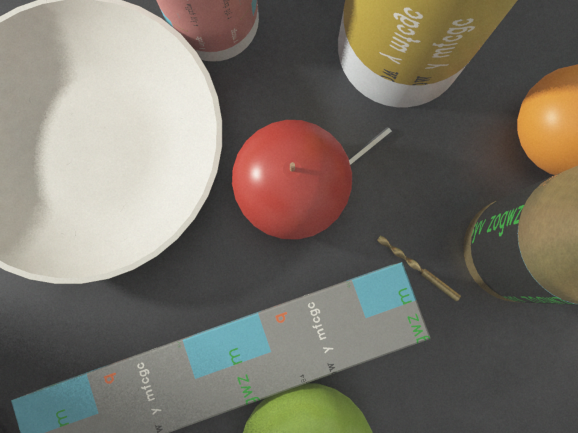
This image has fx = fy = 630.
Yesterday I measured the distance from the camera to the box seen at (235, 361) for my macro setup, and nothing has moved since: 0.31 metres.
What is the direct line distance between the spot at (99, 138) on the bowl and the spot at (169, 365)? The 3D distance between the spot at (99, 138) on the bowl and the spot at (169, 365) comes to 0.141 metres.
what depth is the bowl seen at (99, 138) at Seen from the camera, the bowl seen at (99, 138) lies at a depth of 0.365 metres.
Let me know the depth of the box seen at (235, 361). The range from the camera to the box seen at (235, 361) is 0.31 metres.
